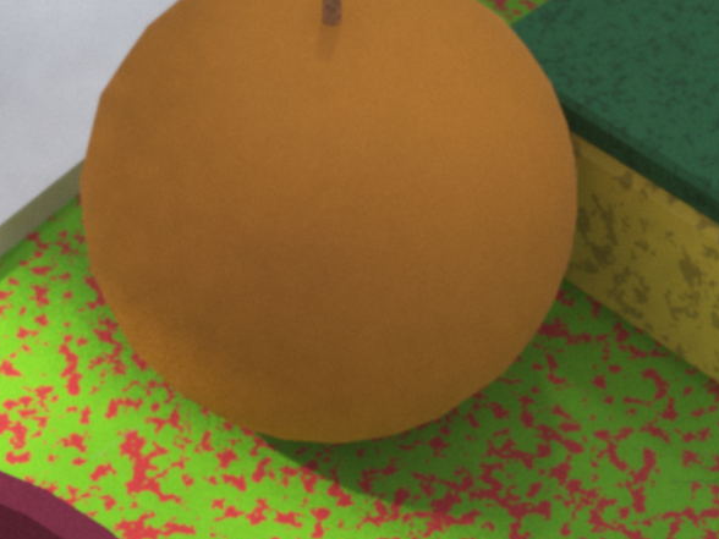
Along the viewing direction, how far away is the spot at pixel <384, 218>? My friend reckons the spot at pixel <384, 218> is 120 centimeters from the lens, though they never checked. 24.7 centimeters
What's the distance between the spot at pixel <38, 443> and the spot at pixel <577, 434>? 7.8 centimeters
